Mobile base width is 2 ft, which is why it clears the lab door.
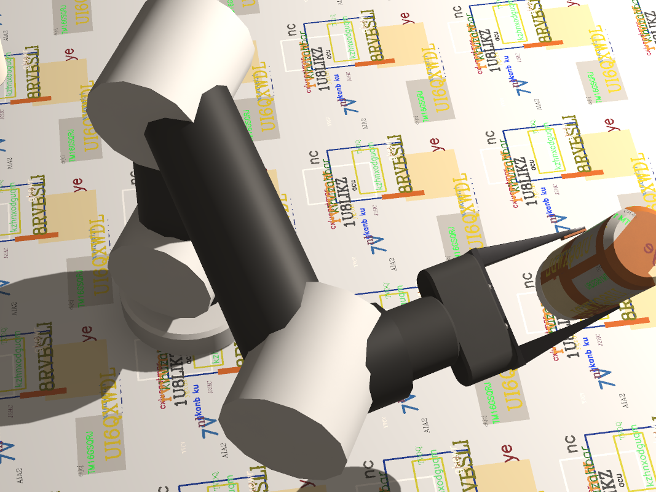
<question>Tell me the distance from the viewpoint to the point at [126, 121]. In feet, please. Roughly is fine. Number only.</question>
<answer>5</answer>
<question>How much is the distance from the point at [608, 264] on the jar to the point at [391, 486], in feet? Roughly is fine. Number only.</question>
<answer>1</answer>
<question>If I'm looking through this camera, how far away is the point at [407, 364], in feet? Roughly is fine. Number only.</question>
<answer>4</answer>
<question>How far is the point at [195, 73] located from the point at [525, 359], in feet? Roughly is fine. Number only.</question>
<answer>1</answer>
